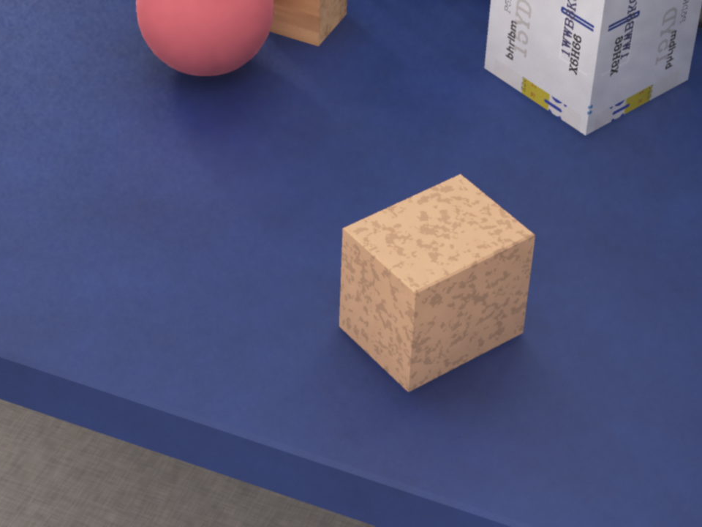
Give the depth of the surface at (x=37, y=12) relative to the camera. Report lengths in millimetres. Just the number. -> 969
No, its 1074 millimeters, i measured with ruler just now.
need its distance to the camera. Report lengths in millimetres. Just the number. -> 1074
